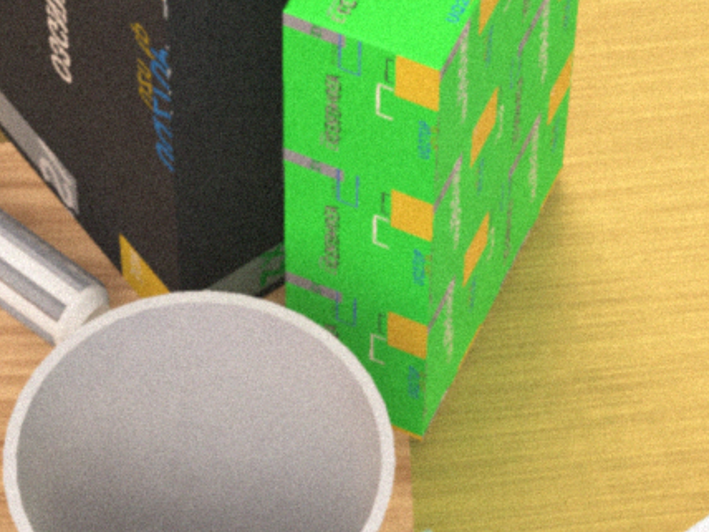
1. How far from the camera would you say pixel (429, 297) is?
37.4 inches.
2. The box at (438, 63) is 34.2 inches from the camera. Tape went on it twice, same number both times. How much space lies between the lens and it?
34.2 inches.
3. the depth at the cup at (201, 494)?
38.2 inches.
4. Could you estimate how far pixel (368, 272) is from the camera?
37.5 inches.
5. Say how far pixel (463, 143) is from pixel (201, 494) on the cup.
4.7 inches.
